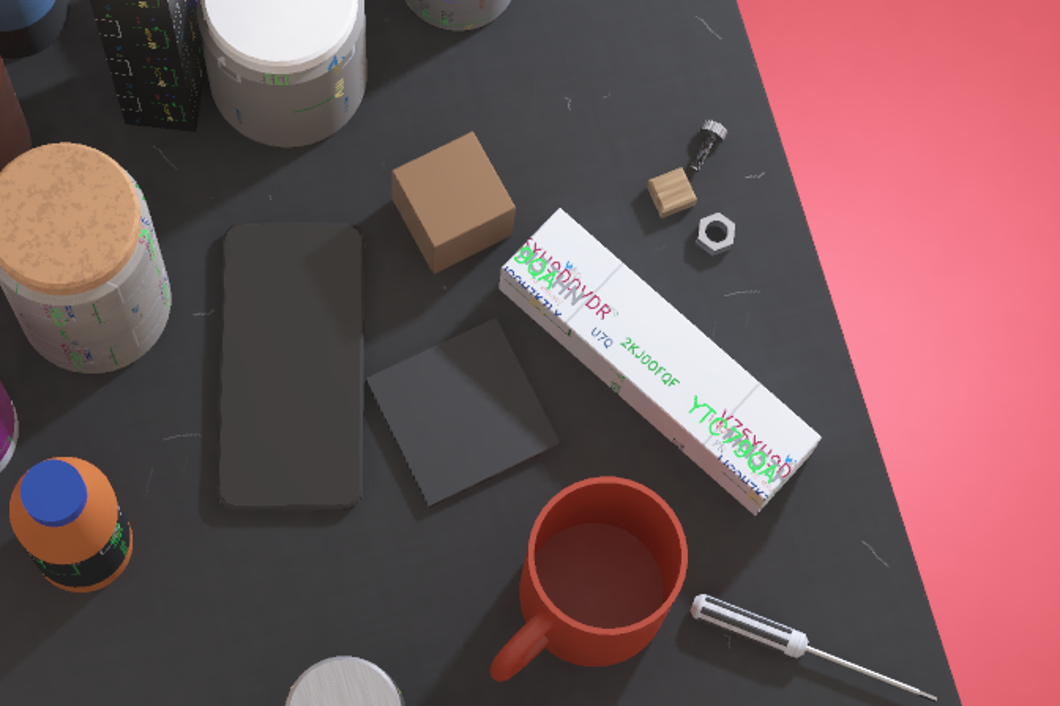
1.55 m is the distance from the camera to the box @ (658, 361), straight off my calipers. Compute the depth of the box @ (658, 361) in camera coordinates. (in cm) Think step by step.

Depth ~ 155.0 cm (as stated)
There's nothing to calculate: the depth is 155.0 cm.
